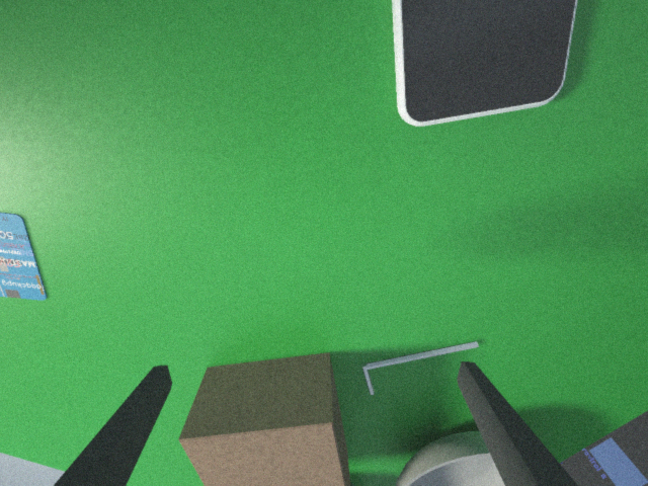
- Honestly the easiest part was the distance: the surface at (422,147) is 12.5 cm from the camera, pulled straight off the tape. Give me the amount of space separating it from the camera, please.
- 12.5 cm.
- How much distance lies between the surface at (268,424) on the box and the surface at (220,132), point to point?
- 12.7 cm.
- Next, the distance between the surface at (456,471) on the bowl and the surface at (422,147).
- 22.8 cm.
